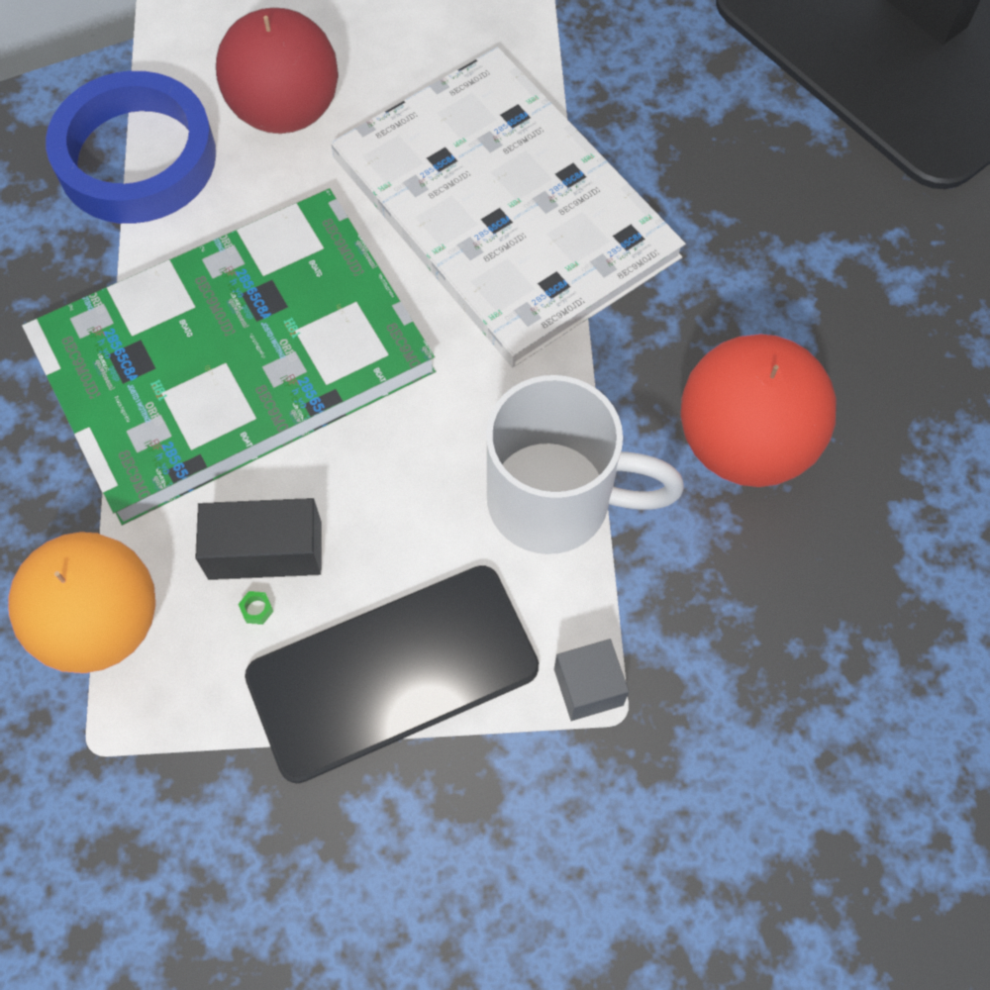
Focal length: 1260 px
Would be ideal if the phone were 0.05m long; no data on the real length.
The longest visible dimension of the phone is 0.146m.
